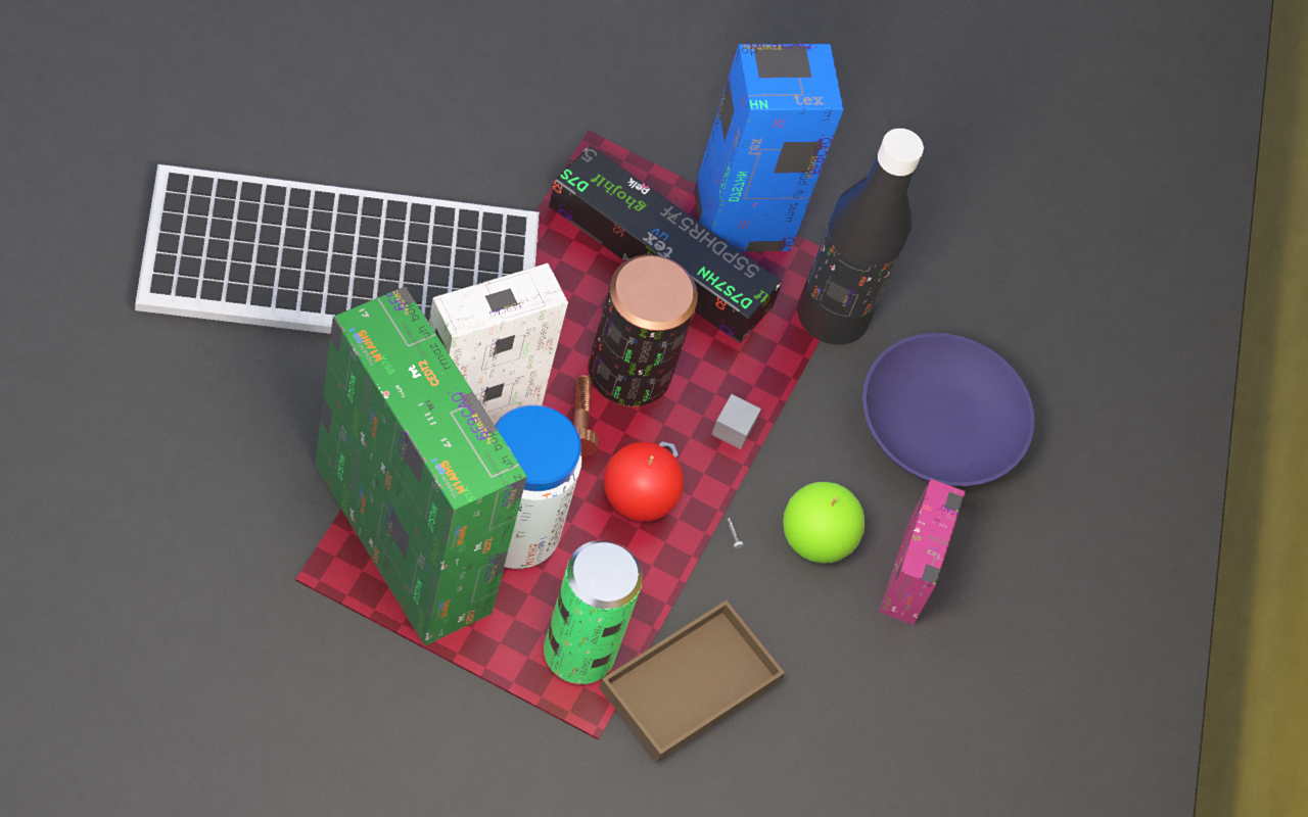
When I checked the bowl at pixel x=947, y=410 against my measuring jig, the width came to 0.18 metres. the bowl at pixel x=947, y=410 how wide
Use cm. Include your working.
Physical span: about 18.0 cm (from the question)
Answer: 18.0 cm
